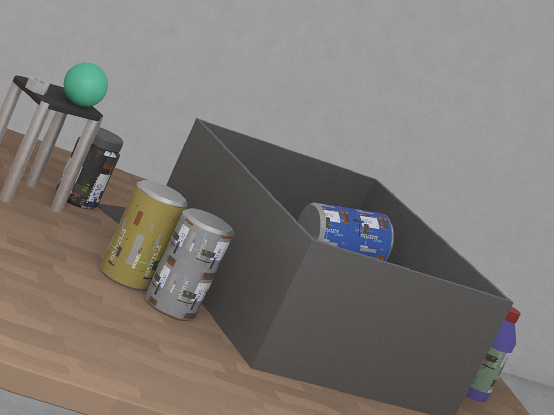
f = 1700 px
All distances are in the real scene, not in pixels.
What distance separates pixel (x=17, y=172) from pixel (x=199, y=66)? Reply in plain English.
Estimated: 269 cm.
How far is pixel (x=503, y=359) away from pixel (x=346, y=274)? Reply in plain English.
Estimated: 36 cm.
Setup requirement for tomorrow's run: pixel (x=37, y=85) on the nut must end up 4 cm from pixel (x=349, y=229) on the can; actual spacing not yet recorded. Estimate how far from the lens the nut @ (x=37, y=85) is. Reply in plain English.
Approximately 214 cm.
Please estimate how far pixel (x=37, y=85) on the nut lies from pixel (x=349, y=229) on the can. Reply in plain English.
Looks like 44 cm.
